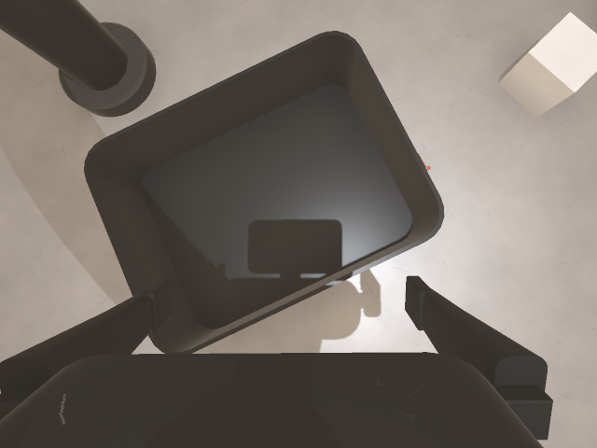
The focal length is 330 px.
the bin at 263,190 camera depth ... 0.32 meters
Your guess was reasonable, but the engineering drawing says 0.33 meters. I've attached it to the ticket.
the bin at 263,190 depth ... 0.33 meters
